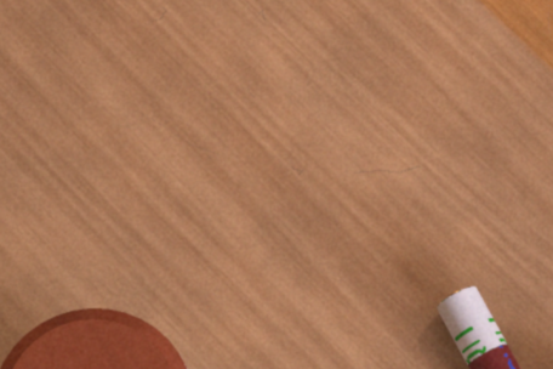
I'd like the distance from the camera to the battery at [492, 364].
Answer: Approximately 27.4 inches.
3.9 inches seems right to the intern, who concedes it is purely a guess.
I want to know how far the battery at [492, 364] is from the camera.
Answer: Estimated at 27.4 inches.
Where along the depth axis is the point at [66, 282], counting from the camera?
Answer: 28.4 inches, roughly.
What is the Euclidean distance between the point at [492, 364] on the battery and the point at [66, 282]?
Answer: Roughly 5.6 inches.
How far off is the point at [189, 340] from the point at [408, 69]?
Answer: It's about 4.6 inches.
